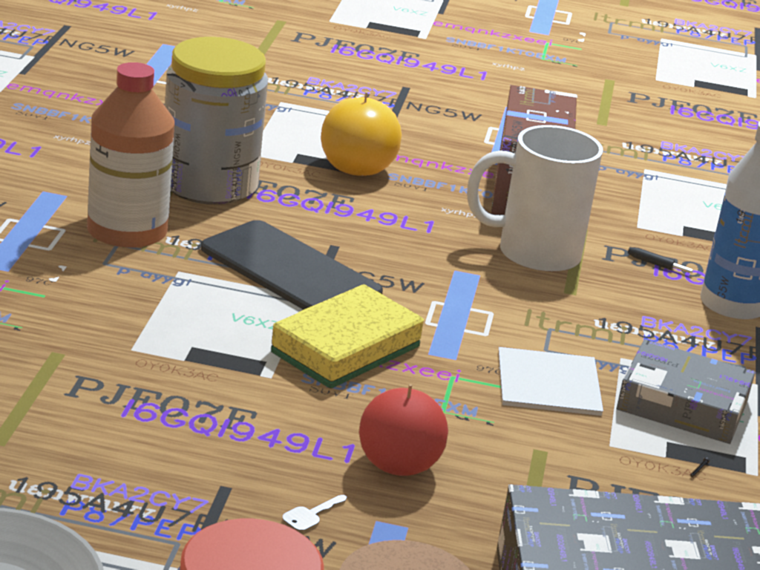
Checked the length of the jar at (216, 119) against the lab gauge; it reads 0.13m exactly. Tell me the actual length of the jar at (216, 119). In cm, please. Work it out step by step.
Real size: about 13.0 cm (your figure)
So the length is 13.0 cm.
